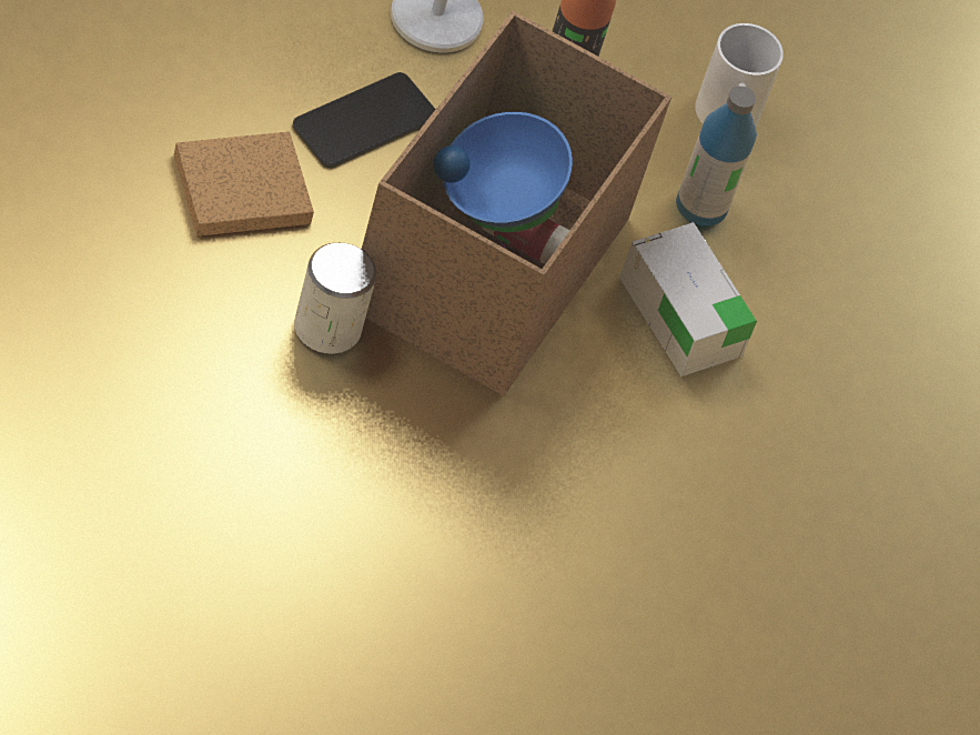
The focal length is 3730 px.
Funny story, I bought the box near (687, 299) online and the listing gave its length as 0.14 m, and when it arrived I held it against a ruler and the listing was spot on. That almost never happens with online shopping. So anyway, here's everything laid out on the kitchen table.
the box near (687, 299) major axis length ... 0.14 m
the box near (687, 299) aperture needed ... 0.09 m
